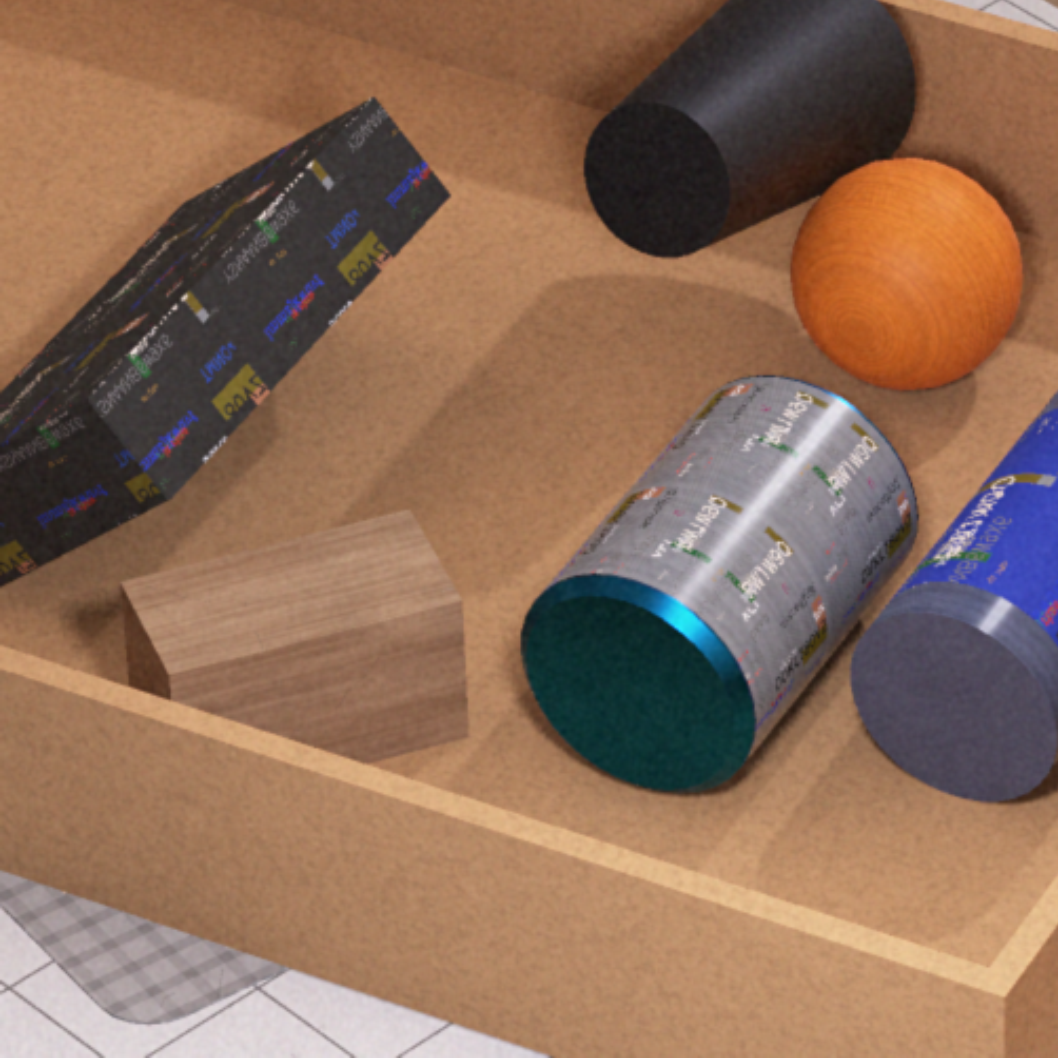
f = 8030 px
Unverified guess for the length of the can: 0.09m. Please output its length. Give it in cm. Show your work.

Depth ≈ 226.9 cm
Opposite edges: (580, 751), (864, 417)
Apparent size = sqrt((864 - 580)^2 + (751 - 417)^2) = 438 px
Actual size = depth * apparent size / focal length = 226.9 * 438 / 8030 = 12.4 cm
